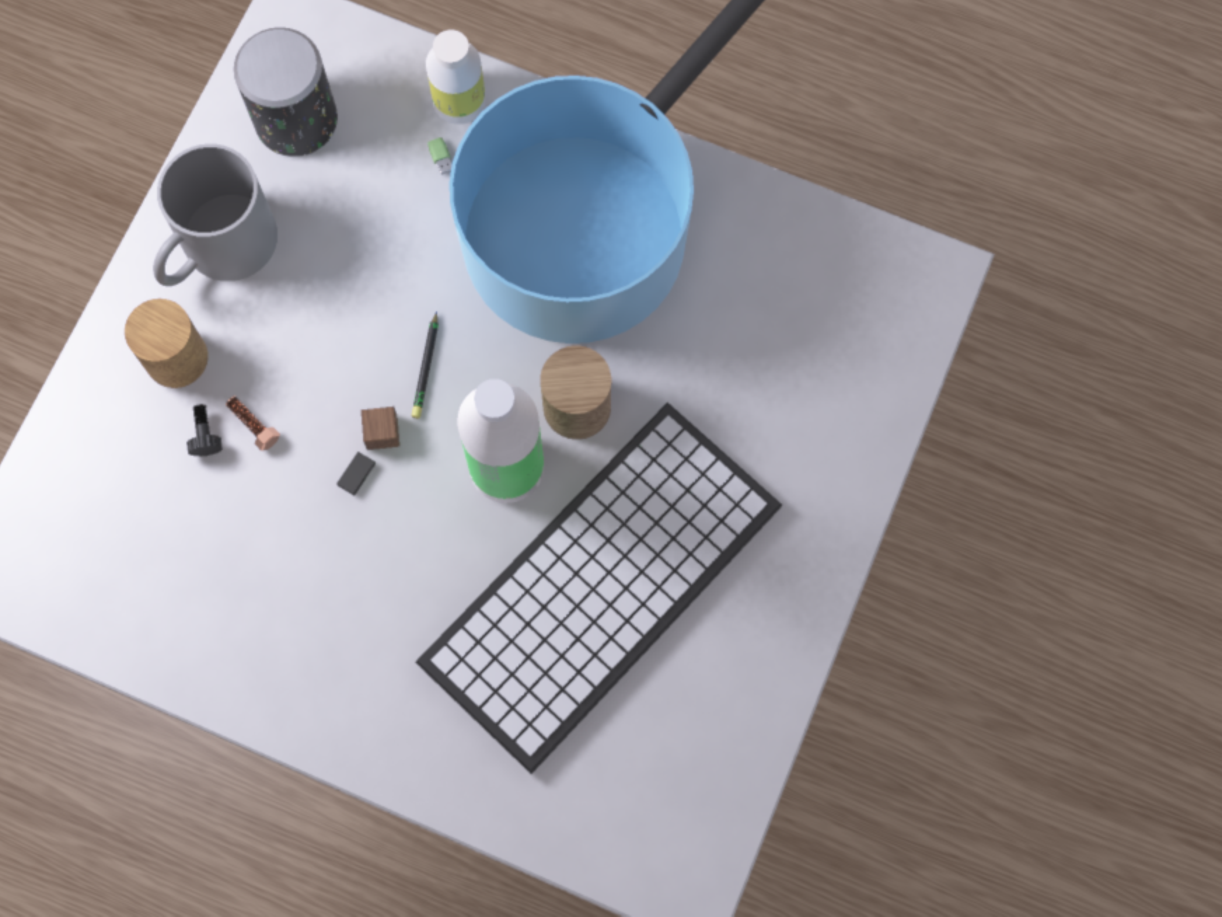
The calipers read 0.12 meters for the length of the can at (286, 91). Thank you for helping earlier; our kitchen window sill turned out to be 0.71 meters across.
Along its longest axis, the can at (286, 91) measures 0.12 meters.
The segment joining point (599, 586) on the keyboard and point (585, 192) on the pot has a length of 0.36 meters.
